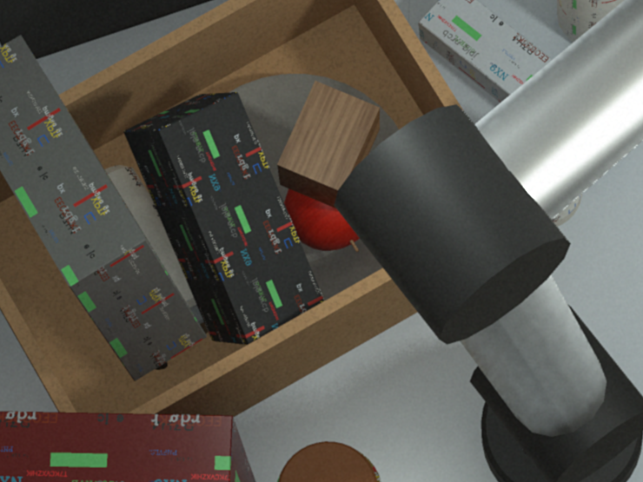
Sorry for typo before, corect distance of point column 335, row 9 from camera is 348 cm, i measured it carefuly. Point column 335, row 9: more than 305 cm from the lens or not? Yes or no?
yes
